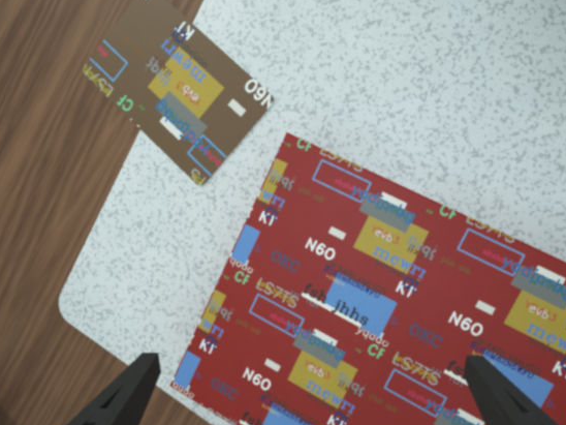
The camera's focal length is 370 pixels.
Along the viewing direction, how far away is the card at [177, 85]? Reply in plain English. I'd say 176 mm.
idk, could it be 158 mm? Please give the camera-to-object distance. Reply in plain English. Depth: 176 mm.
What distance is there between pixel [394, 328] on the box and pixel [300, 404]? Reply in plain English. Approximately 48 mm.
